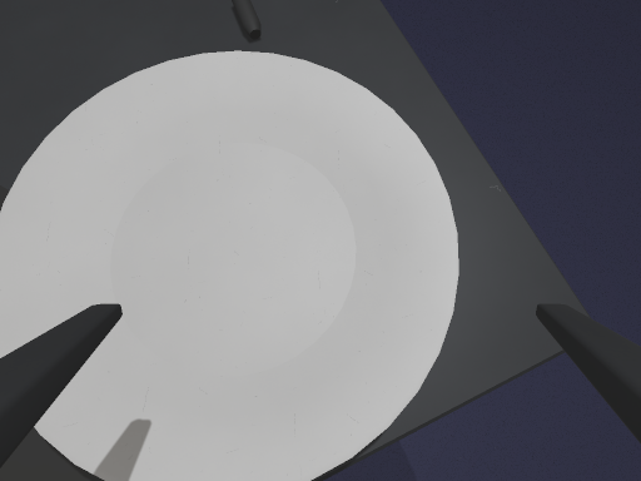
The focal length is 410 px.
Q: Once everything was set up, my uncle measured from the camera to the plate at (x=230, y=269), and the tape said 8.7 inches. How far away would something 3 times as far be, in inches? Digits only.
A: 26.1
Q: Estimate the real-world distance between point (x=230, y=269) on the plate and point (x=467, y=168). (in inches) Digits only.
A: 6
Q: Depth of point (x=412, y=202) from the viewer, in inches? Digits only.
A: 8.7
